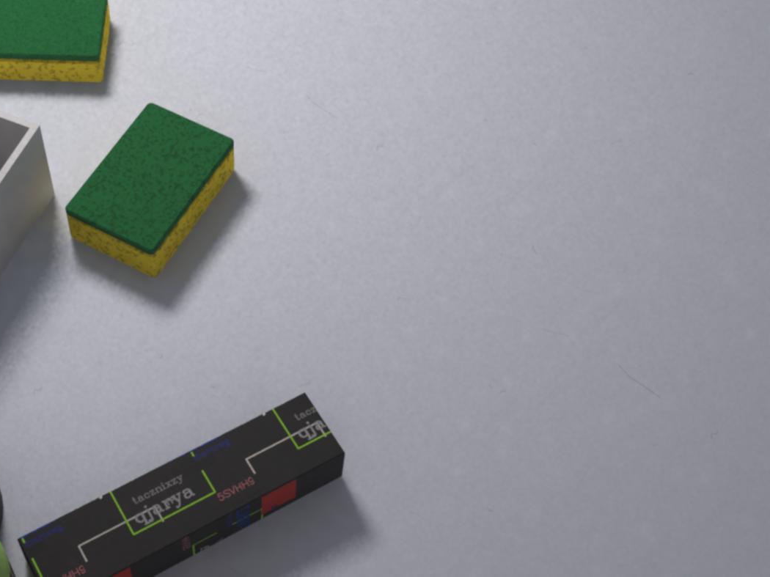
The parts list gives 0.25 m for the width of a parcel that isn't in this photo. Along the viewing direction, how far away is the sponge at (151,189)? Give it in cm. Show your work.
Physical size ≈ 7.6 cm
Opposite edges: (106, 155), (196, 220)
Size in pixels = √((196 - 106)² + (220 - 155)²) = 111 px
Focal length ≈ 1300 px
Depth = focal length × physical size / size in pixels = 1300 × 7.6 / 111 = 89.0 cm
